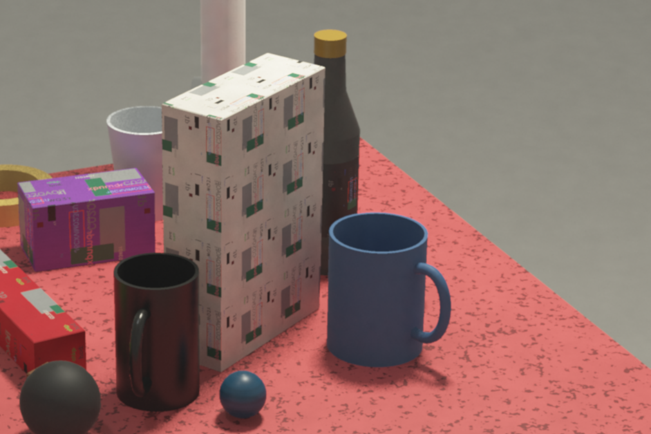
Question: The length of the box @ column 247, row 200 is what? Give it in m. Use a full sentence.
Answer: The true length of the box @ column 247, row 200, not its pixel size, is 0.26 m.

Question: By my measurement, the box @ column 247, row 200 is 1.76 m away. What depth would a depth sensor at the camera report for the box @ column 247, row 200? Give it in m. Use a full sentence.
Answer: The depth of the box @ column 247, row 200 is 1.76 m.

